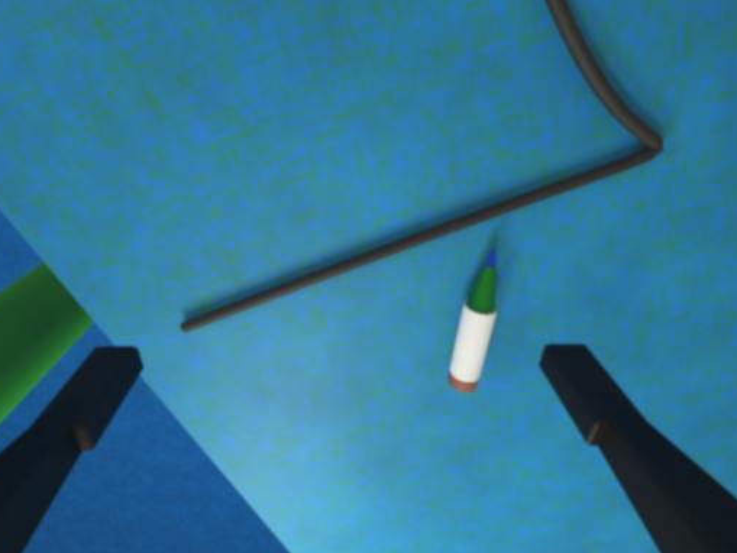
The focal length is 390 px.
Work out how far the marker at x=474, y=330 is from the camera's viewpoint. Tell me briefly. The z-distance from the camera to the marker at x=474, y=330 is 0.21 metres.
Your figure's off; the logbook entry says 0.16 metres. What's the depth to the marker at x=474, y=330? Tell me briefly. In camera coordinates, the marker at x=474, y=330 has a depth of 0.16 metres.
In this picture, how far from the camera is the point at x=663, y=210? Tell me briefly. The camera is separated from the point at x=663, y=210 by 0.15 metres.
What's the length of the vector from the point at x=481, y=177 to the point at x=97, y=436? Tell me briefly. The Euclidean distance from the point at x=481, y=177 to the point at x=97, y=436 measures 0.13 metres.
